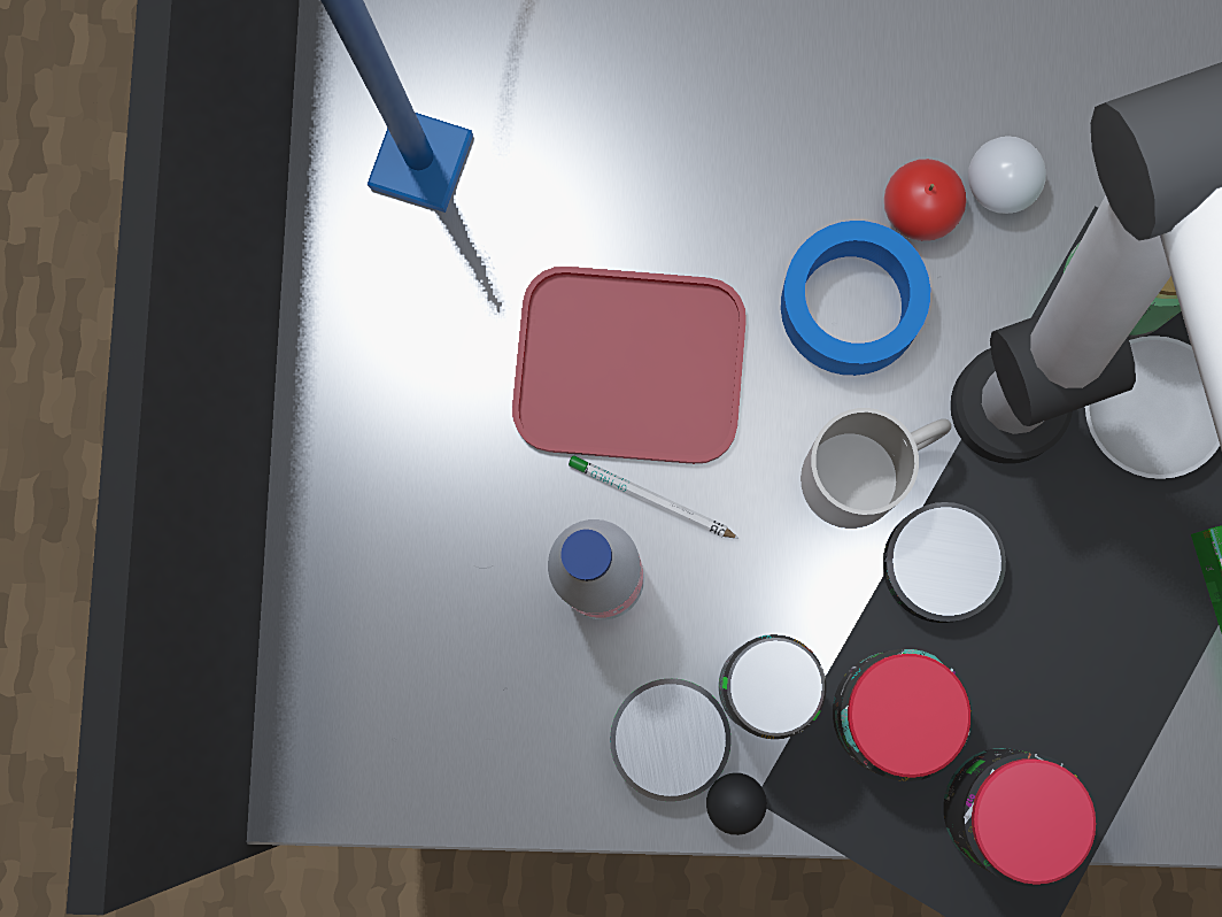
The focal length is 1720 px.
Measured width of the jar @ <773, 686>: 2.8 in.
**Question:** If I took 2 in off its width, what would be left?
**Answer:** 0.8 in

